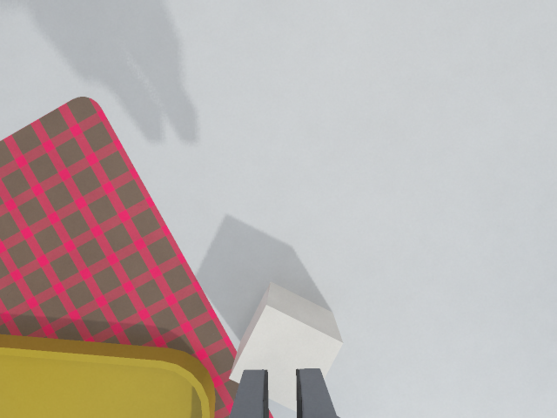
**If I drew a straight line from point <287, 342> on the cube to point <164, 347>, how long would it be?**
11.2 cm

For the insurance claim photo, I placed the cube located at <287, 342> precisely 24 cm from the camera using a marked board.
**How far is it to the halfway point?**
12 cm

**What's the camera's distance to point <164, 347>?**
30.1 cm

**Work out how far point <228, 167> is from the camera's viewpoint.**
29 cm

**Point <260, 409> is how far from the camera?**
13.4 cm

